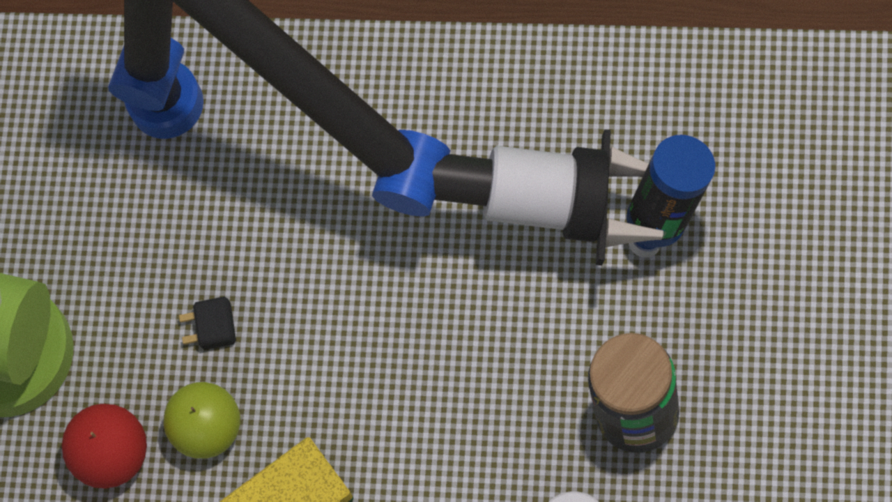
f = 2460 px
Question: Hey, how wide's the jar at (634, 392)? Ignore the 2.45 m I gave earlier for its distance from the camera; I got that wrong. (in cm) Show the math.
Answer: Depth ≈ 212.7 cm
Edge pixels: (591, 397), (677, 388)
Apparent size = √((677 − 591)² + (397 − 388)²) = 86 px
True size = depth × apparent size ÷ focal length = 212.7 × 86 ÷ 2460 = 7.4 cm
